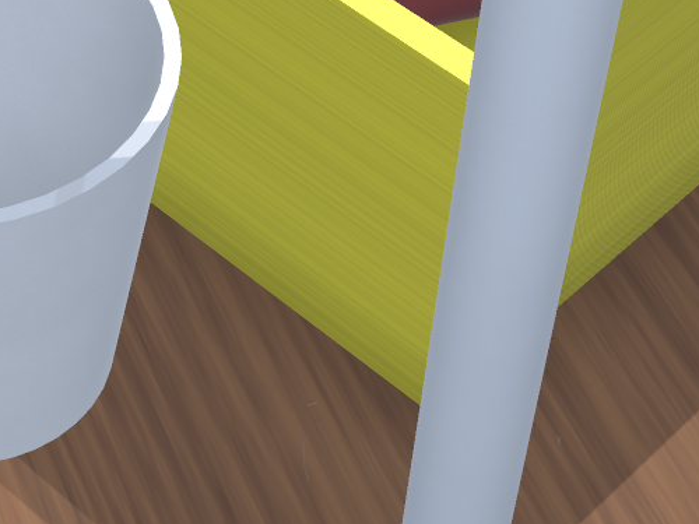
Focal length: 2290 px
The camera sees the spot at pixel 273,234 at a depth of 87.3 centimeters.
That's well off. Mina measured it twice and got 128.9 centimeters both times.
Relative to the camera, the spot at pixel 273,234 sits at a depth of 128.9 centimeters.
